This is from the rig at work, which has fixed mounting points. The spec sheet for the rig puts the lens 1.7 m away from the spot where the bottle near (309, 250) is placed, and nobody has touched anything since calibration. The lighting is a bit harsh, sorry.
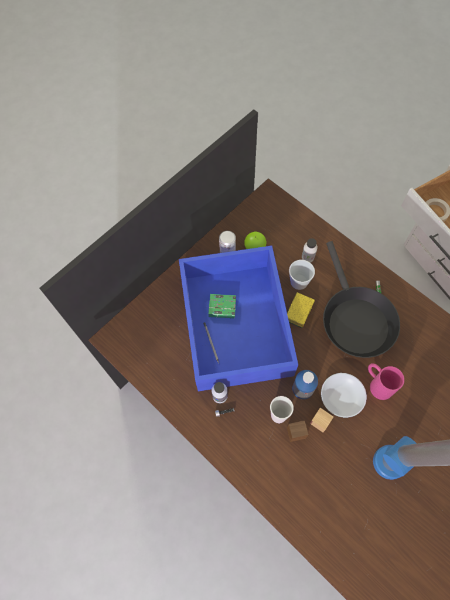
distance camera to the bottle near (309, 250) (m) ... 1.7
